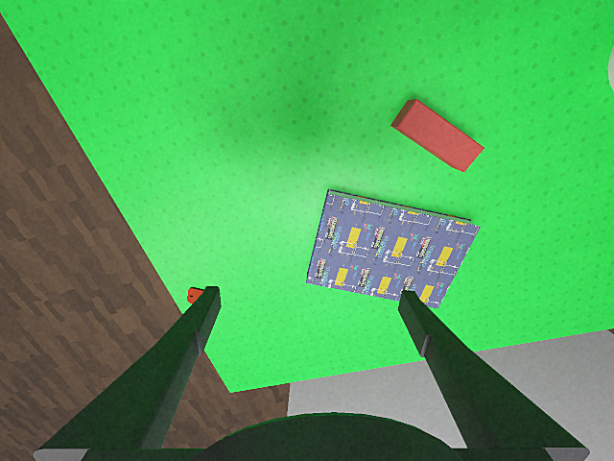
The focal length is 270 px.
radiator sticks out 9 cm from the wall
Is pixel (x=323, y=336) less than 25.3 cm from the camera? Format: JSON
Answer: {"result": false}
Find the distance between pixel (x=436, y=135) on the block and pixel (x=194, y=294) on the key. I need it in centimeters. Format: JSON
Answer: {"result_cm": 35}
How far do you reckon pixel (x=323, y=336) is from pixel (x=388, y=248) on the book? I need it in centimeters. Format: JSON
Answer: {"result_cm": 17.7}
